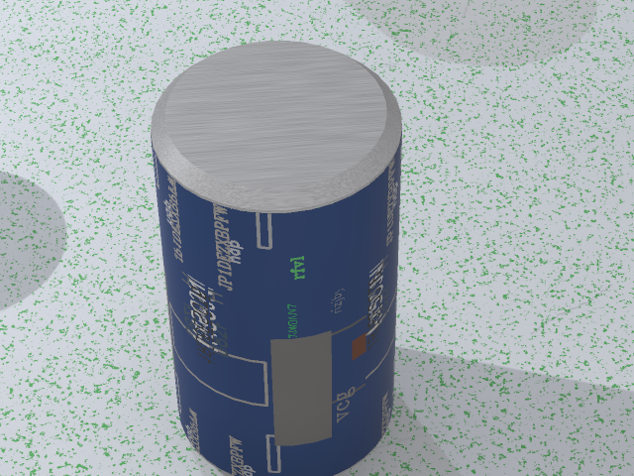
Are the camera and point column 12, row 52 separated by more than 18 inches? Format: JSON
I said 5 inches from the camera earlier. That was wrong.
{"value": true}
